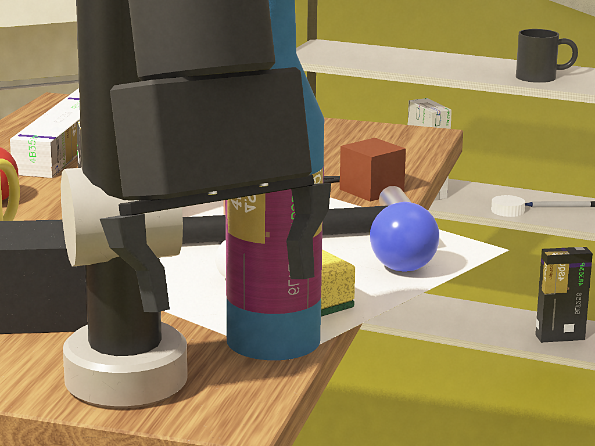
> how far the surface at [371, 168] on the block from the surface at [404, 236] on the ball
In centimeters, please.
Approximately 21.2 centimeters
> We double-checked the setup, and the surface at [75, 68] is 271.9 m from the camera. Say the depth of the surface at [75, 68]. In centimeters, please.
Roughly 271.9 centimeters. The 271.9 m figure must have the wrong number or unit.
